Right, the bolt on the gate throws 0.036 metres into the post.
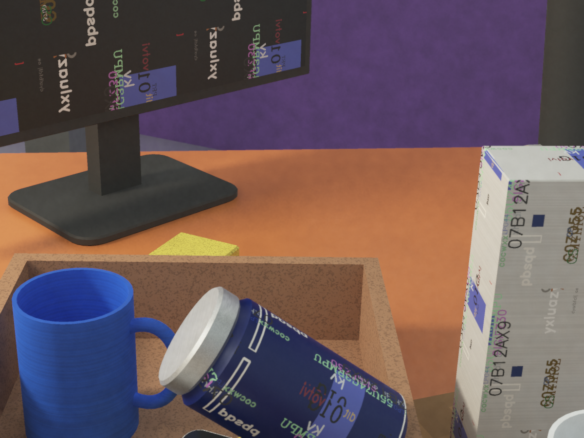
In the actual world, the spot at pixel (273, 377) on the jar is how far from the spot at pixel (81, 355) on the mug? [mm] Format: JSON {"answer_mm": 161}
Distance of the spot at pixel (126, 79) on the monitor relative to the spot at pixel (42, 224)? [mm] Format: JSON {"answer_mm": 179}
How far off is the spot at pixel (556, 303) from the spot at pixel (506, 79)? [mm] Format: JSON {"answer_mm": 2550}
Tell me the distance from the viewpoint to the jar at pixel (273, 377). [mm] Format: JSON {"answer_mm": 536}
